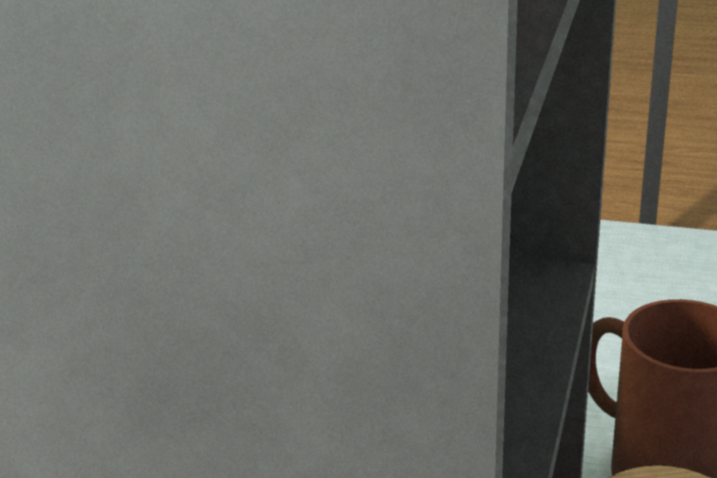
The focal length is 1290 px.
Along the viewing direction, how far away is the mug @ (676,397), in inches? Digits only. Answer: 28.9
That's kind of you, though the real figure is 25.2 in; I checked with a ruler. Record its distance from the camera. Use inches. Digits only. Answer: 25.2
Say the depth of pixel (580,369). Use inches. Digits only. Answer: 22.6
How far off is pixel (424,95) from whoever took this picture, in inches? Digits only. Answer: 9.5
